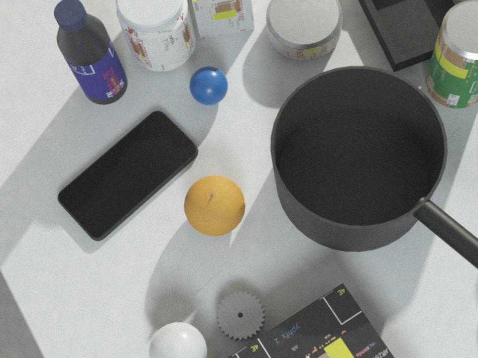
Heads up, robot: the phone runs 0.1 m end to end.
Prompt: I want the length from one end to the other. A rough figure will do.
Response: 0.1 m

